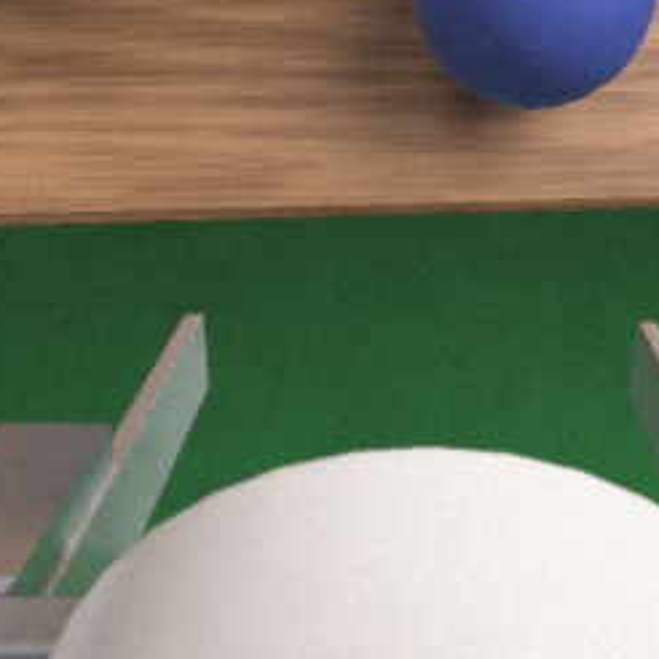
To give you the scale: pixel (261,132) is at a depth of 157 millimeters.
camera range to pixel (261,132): 157 millimeters
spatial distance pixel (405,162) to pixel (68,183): 66 millimeters
